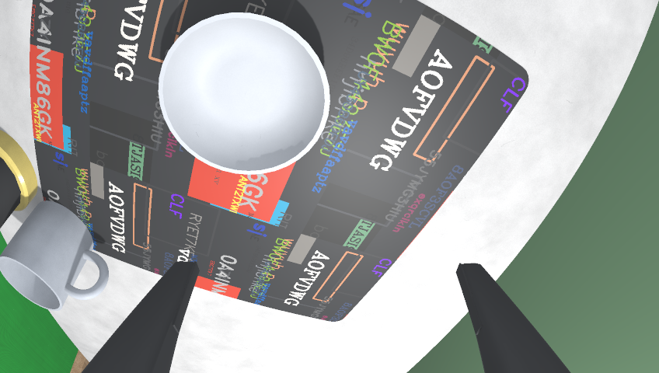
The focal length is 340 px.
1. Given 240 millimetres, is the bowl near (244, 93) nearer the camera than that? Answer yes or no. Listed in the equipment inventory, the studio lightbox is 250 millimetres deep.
yes
